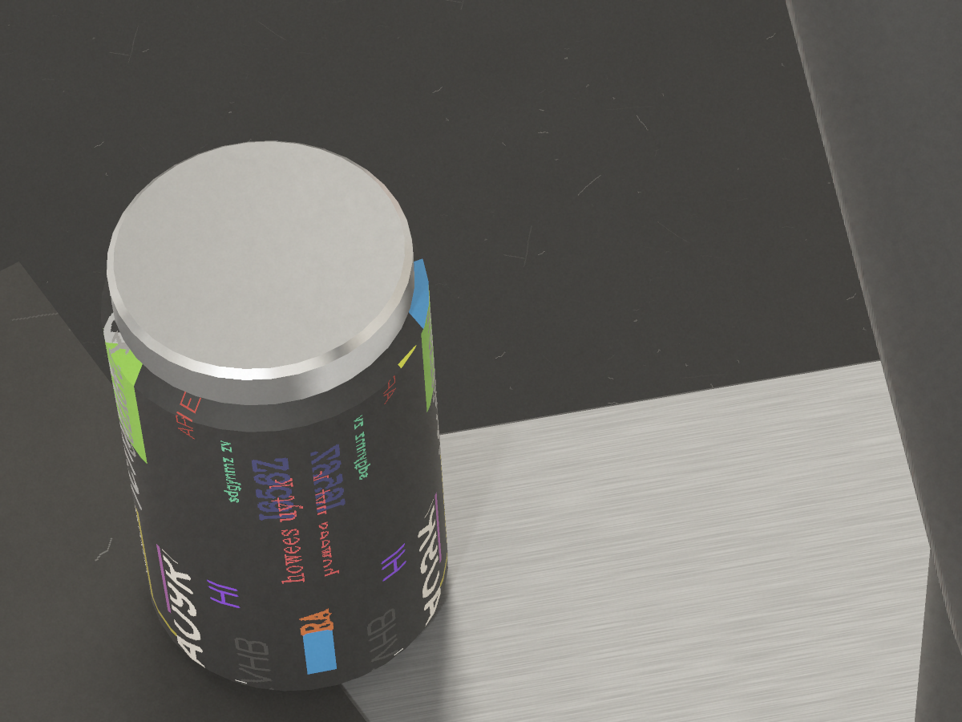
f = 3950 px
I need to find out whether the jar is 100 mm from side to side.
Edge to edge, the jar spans 87 mm.
